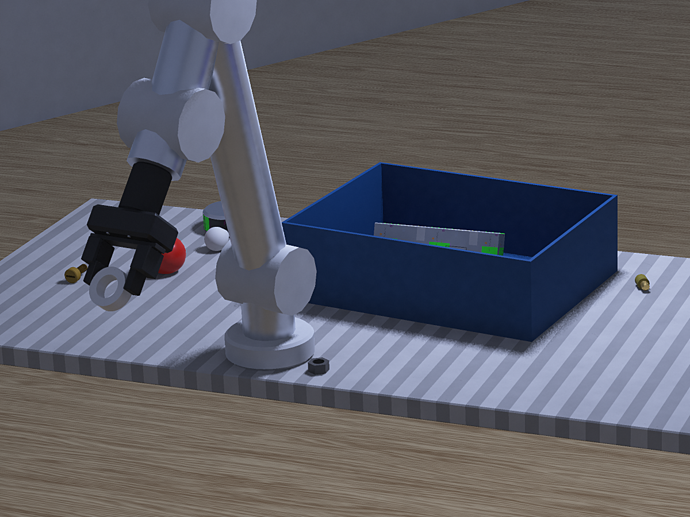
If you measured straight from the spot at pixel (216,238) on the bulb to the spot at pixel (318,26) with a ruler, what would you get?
About 382 cm, straight-line.
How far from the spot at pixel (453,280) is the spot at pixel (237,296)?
Roughly 31 cm in a straight line.
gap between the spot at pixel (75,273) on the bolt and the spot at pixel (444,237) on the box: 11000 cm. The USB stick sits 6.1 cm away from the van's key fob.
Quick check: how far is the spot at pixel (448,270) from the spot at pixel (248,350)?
approx 31 cm
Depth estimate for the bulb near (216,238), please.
Its depth is about 367 cm.
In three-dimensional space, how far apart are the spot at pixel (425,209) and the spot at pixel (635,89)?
They're about 338 cm apart.
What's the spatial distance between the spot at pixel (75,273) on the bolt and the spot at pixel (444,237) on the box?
I think there's been a mix-up: it looks like 58 cm, not 11000 cm.
